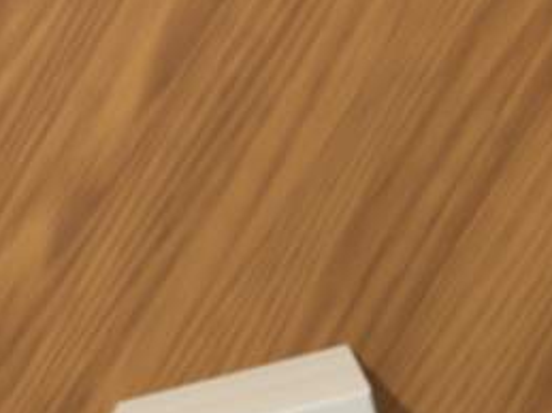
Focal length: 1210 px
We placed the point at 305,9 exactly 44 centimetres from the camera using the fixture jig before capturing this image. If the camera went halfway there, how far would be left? 22 centimetres
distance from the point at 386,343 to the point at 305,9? around 12.6 centimetres
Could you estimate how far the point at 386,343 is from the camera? around 44.5 centimetres
